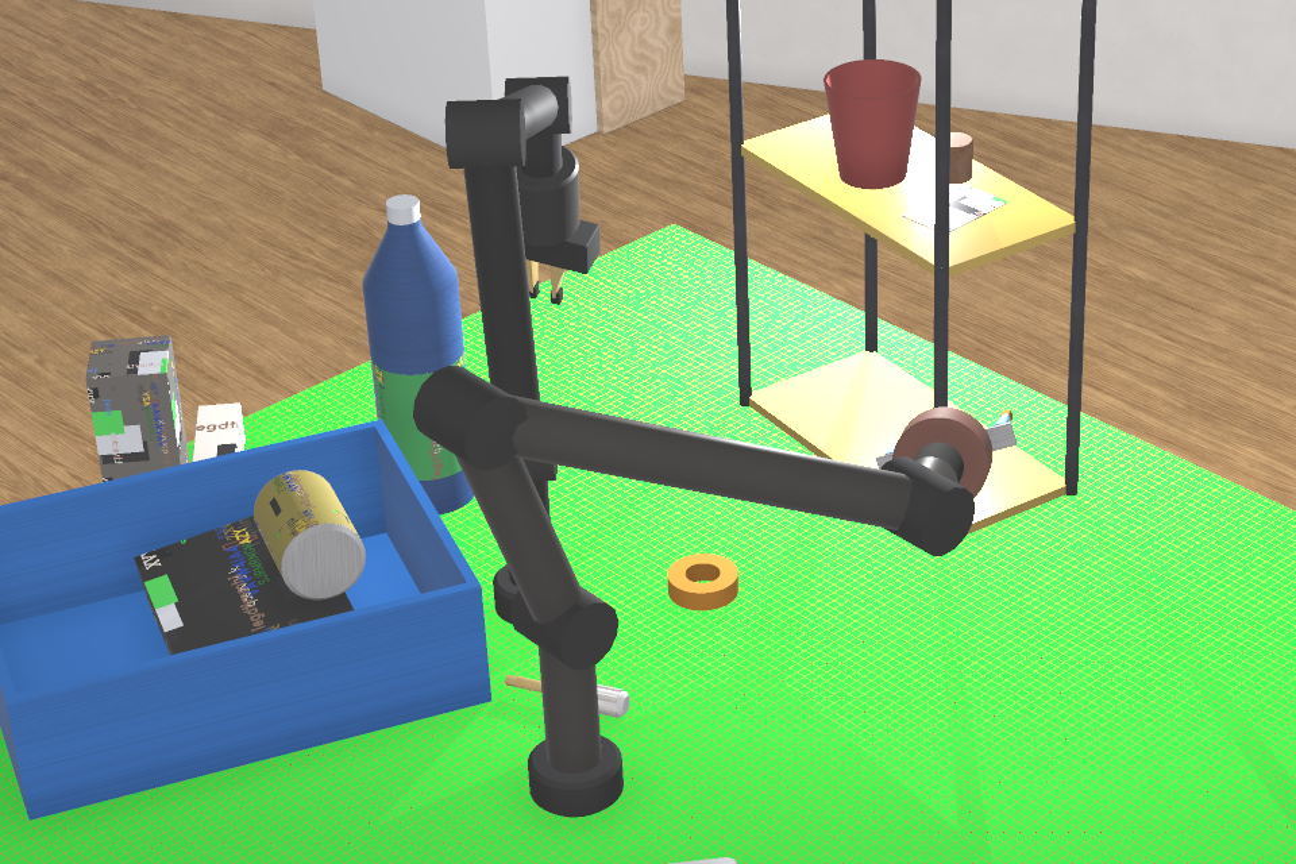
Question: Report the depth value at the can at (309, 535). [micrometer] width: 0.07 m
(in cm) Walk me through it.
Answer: Physical span: about 7.0 cm (given)
Endpoints: (271, 554), (347, 516)
Apparent span = sqrt((347 - 271)^2 + (554 - 516)^2) = 85 px
Focal length: about 2870 px
Depth = focal length * physical span / apparent span = 2870 * 7.0 / 85 = 236.4 cm
